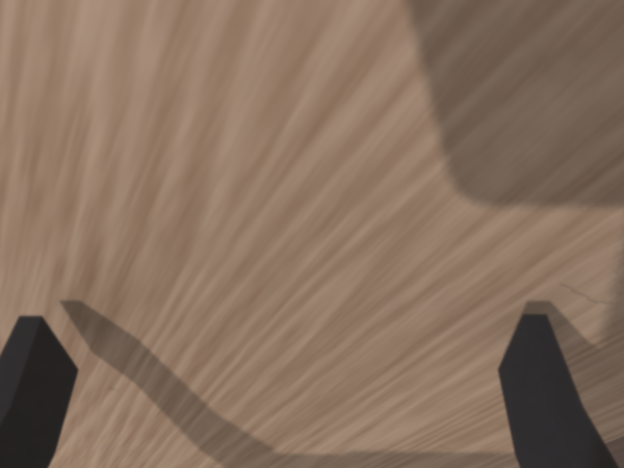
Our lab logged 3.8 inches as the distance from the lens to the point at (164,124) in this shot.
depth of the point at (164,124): 3.8 inches
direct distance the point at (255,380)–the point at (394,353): 1.6 inches
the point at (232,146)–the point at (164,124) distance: 0.4 inches
